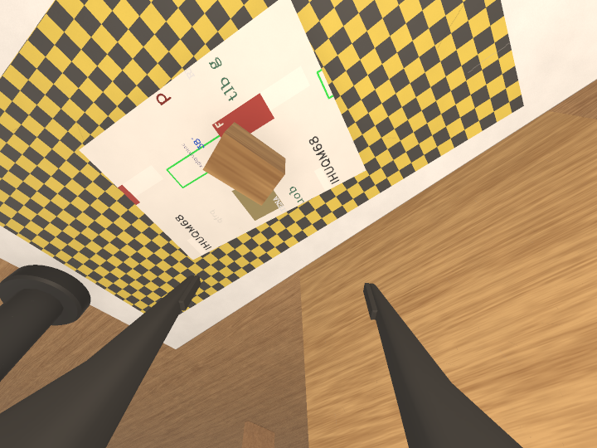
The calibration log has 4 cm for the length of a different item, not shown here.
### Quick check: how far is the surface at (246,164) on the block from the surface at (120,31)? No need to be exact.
14 cm

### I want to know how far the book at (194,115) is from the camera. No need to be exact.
22 cm

